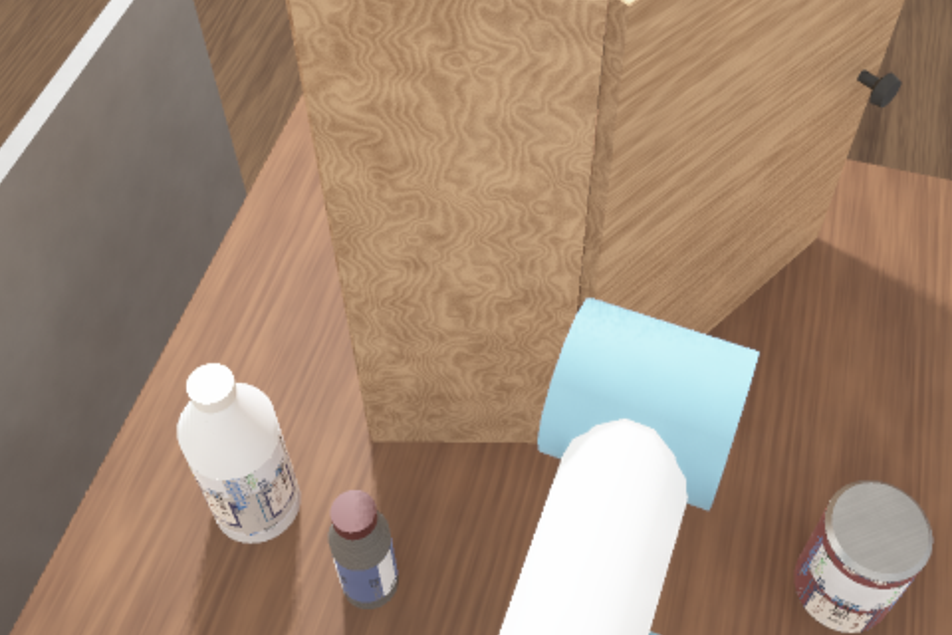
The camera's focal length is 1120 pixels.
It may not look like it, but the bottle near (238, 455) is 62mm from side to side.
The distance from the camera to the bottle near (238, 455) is 758mm.
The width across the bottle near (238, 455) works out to 62mm.
